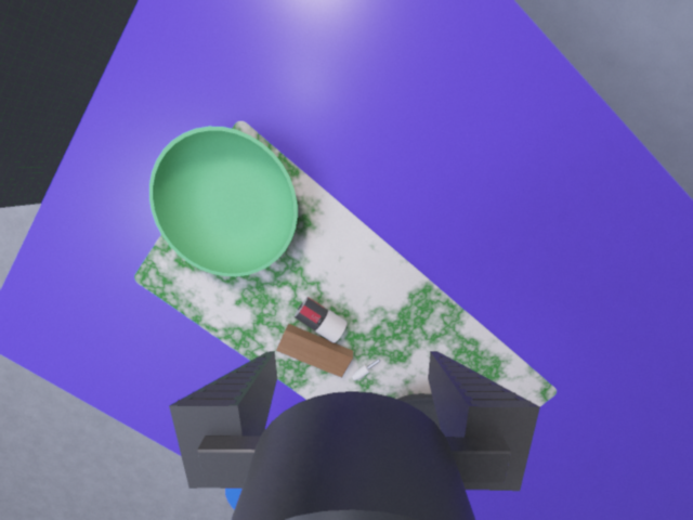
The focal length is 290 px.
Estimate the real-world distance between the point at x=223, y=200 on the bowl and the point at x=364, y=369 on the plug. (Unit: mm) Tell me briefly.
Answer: approx 235 mm
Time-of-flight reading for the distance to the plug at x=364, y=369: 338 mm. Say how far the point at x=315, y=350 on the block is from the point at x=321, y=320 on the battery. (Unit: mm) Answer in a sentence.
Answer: I get 43 mm.
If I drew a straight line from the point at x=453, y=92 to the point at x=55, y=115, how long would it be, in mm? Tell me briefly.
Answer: Straight line: 643 mm.
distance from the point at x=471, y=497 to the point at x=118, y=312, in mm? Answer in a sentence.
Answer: I get 522 mm.
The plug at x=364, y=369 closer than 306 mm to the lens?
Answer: Nope
